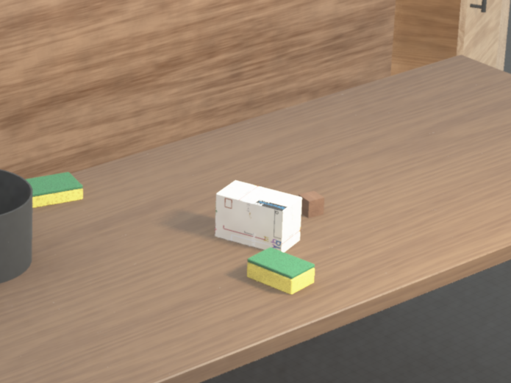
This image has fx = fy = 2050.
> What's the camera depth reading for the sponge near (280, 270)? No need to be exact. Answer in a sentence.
The sponge near (280, 270) has a depth from the camera of 3.1 meters.
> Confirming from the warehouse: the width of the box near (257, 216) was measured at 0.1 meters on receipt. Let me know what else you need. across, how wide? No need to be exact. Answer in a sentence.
Width-wise, the box near (257, 216) comes in at 0.1 meters.
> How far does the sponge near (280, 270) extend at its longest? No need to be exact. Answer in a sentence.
The overall length of the sponge near (280, 270) works out to 0.1 meters.
